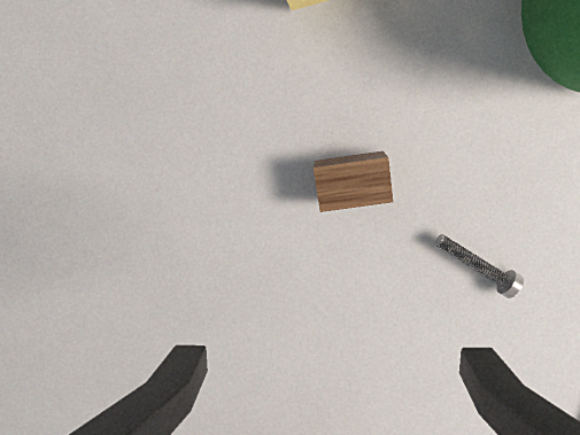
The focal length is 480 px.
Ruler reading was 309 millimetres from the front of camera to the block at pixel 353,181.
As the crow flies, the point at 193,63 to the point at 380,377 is 277 millimetres.
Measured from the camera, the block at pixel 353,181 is 309 millimetres away.
